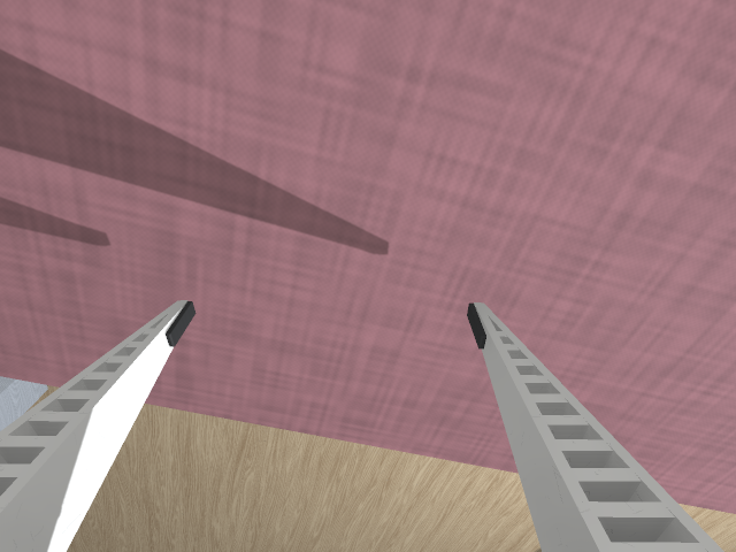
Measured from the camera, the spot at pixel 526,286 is 5.8 in away.
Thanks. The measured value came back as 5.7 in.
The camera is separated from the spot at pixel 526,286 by 5.7 in.
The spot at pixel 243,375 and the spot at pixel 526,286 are 5 in apart.
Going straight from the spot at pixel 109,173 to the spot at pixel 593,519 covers 6.1 in.
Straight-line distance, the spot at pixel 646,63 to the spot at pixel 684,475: 8.3 in.
